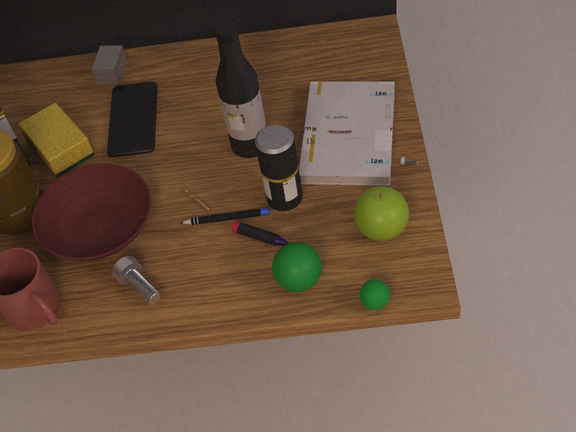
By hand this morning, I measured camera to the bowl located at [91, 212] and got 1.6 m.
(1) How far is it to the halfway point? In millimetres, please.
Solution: 800
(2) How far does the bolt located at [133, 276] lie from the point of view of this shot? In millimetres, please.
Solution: 1464
